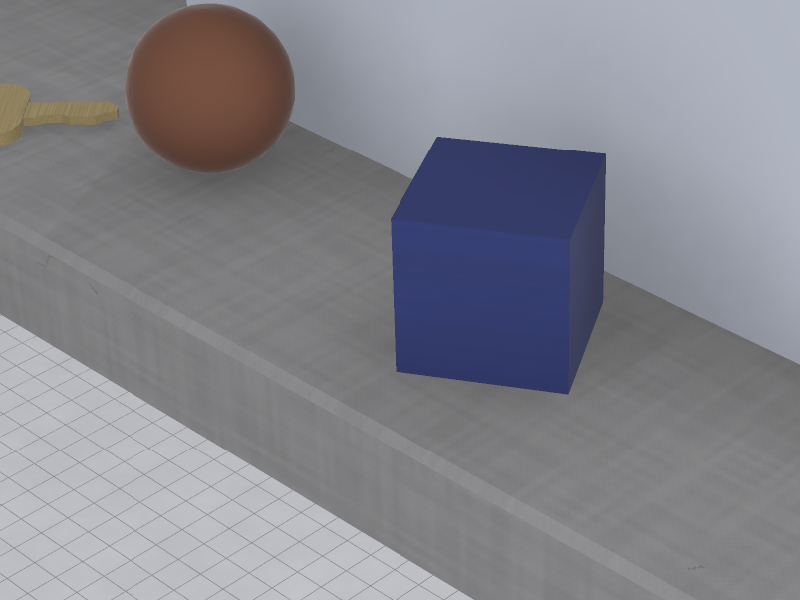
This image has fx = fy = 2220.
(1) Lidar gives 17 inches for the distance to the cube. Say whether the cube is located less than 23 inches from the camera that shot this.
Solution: Yes
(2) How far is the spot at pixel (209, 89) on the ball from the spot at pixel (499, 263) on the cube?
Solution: Approx. 4 inches
